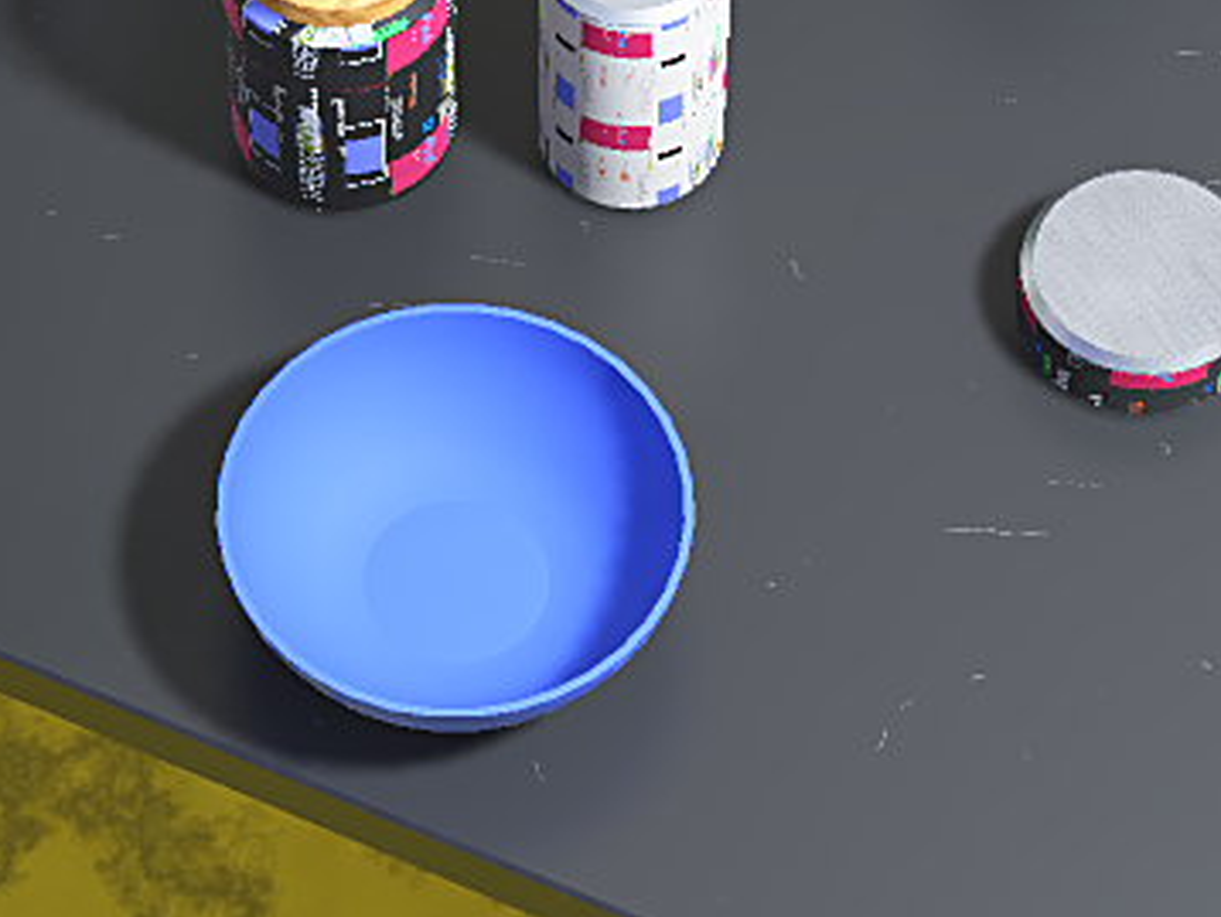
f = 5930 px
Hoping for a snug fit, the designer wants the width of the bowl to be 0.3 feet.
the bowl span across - 0.5 feet.
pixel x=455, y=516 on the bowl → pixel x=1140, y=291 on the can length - 0.8 feet.
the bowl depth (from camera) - 6.7 feet.
